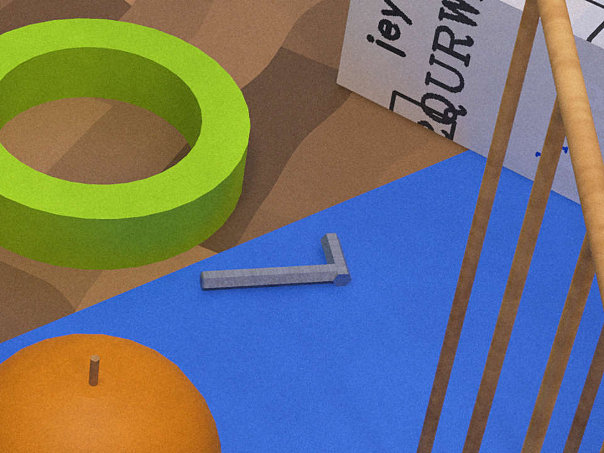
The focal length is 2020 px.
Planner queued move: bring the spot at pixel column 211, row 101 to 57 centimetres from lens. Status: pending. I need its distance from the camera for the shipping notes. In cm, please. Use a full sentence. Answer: The camera sees the spot at pixel column 211, row 101 at a depth of 73.2 centimeters.
